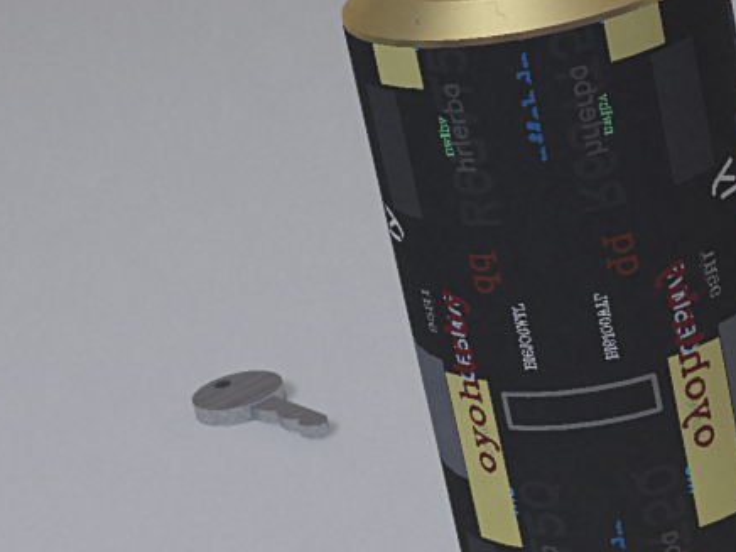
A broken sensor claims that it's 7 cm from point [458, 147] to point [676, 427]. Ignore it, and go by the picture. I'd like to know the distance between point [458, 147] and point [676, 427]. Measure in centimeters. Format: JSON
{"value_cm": 4.9}
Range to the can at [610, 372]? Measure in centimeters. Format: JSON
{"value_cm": 40.5}
